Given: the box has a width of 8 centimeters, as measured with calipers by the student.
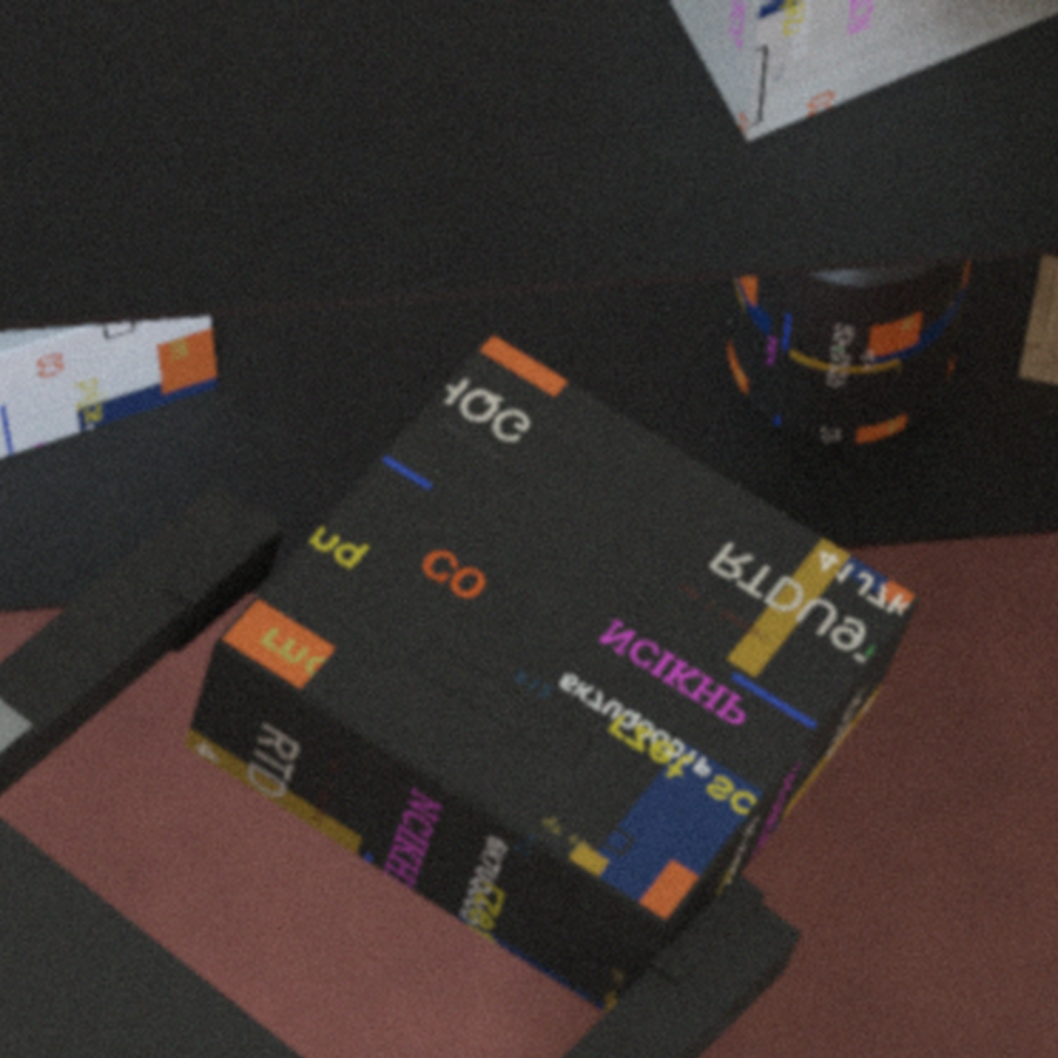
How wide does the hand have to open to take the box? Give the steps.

Physical size: about 8.0 cm, as given
Answer: 8.0 cm
